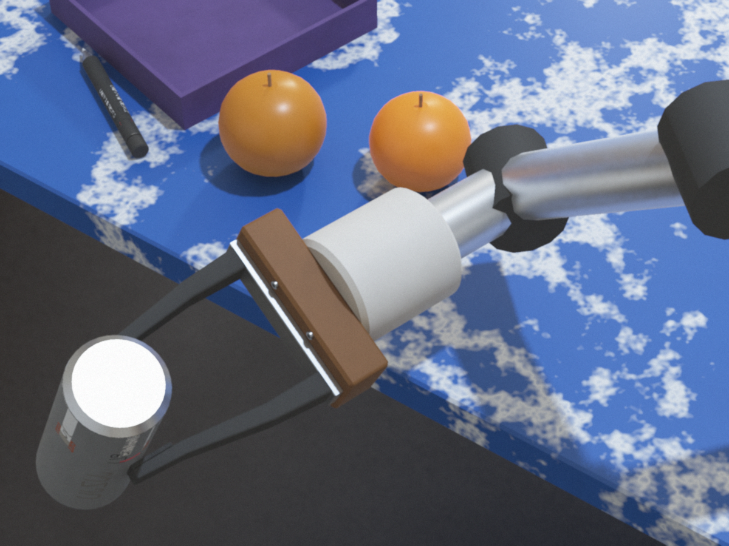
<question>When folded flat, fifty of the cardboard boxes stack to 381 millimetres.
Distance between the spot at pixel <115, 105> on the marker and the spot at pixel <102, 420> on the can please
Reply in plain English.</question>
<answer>About 421 millimetres.</answer>
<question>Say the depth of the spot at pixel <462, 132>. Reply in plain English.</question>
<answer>It's about 1107 millimetres away.</answer>
